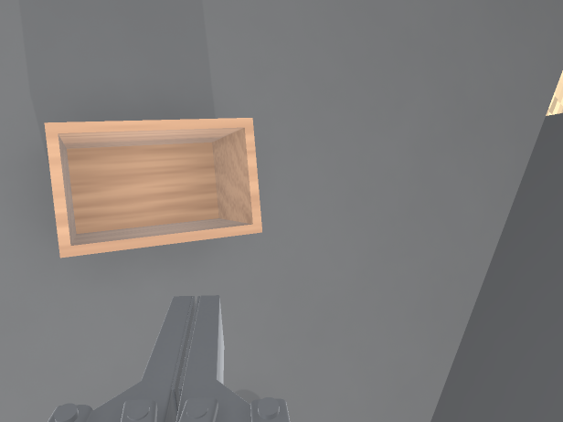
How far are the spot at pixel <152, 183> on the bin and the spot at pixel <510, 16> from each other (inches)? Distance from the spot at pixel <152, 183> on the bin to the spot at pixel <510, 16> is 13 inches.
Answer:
13 inches
